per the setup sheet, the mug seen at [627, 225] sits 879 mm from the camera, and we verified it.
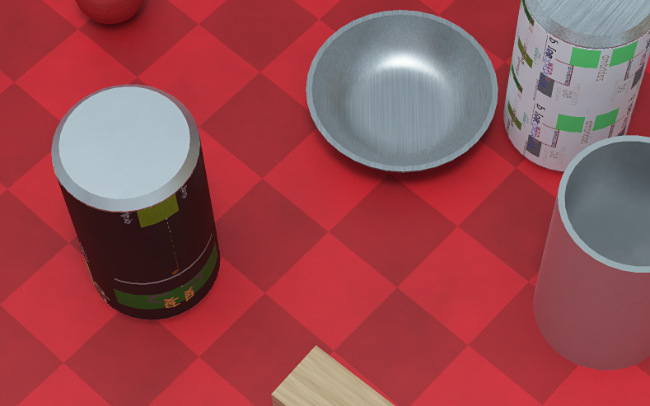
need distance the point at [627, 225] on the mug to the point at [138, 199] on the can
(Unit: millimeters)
Approximately 286 mm
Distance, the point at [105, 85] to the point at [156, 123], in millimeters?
Approximately 190 mm
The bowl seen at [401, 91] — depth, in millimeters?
Approximately 963 mm
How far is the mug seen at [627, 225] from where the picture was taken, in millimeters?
879 mm
